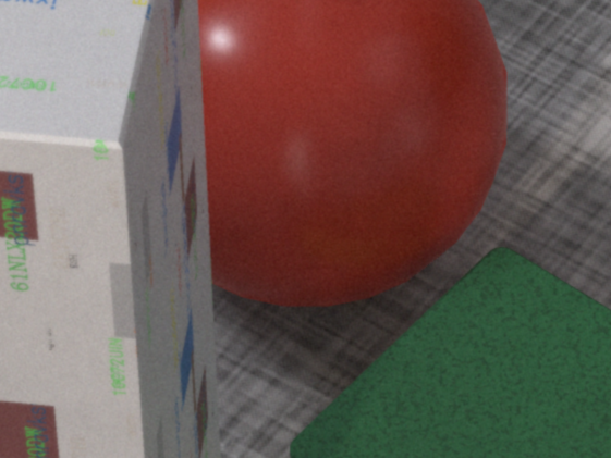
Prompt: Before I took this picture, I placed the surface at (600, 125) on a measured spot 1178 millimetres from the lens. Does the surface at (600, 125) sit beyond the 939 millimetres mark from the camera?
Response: yes

